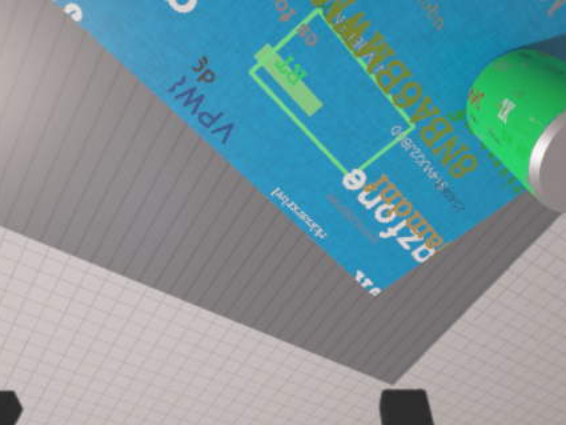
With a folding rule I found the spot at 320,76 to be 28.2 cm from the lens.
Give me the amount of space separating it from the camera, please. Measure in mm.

282 mm

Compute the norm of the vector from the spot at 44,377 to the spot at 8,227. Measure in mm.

approx. 921 mm

